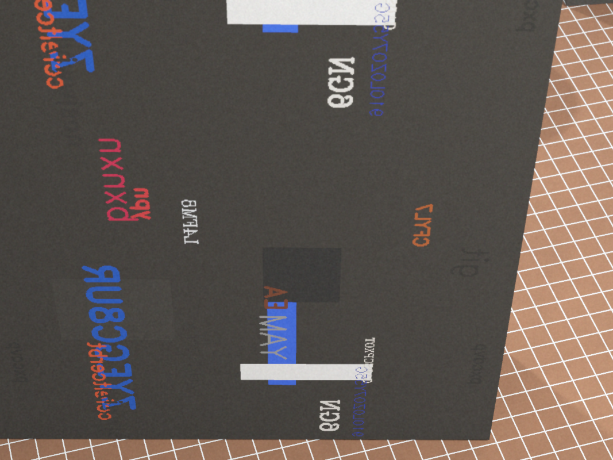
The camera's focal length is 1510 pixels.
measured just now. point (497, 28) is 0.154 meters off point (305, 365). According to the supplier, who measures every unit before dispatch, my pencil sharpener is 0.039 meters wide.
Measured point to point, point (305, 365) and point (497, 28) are 0.154 meters apart.
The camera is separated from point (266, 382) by 0.514 meters.
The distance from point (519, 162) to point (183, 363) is 0.14 meters.
